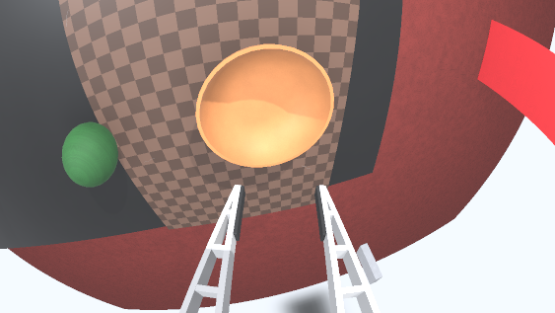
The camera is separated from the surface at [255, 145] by 21.2 cm.
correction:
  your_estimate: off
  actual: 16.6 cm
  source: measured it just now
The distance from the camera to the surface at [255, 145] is 16.6 cm.
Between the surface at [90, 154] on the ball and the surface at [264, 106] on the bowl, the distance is 13 cm.
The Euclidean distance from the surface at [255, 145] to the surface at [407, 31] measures 82.8 cm.
